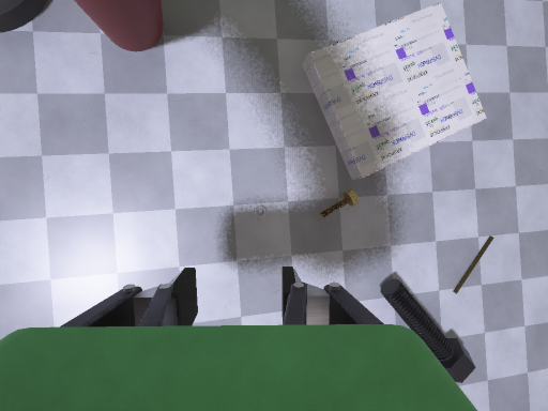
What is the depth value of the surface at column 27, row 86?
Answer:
9.1 in.
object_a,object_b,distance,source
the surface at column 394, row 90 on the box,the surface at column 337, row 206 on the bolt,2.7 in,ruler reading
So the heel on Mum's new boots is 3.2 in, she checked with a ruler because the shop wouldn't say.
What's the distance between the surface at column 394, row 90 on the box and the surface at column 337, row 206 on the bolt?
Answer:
2.7 in.
